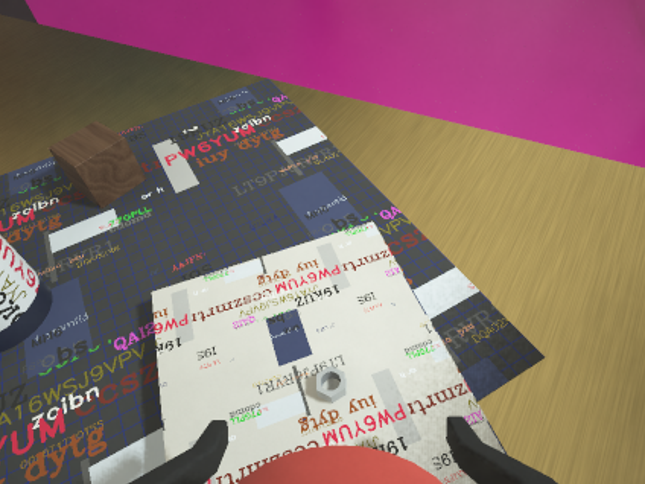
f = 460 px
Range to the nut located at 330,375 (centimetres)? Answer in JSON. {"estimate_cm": 21.2}
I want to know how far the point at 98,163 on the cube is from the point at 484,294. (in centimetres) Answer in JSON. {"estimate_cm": 26.6}
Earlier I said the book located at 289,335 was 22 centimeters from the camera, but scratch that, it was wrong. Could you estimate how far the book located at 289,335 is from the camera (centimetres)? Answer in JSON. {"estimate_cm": 23.3}
